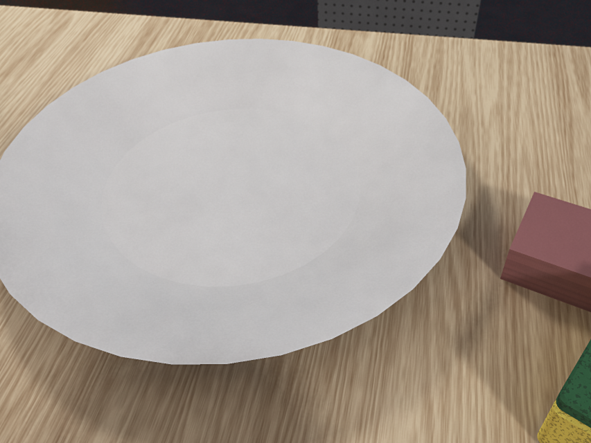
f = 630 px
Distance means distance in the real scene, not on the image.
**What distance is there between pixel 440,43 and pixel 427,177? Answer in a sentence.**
From pixel 440,43 to pixel 427,177 it is 13.9 cm.

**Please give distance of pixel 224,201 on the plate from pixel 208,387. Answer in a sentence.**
Measured point to point, pixel 224,201 on the plate and pixel 208,387 are 9 cm apart.

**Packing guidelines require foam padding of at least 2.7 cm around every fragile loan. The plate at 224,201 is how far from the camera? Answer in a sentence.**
The camera sees the plate at 224,201 at a depth of 28 cm.

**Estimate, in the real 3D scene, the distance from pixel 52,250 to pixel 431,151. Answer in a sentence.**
In the real scene, pixel 52,250 and pixel 431,151 are separated by 16.7 cm, point to point.

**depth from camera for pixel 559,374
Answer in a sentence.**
Measured from the camera, pixel 559,374 is 21.9 cm away.

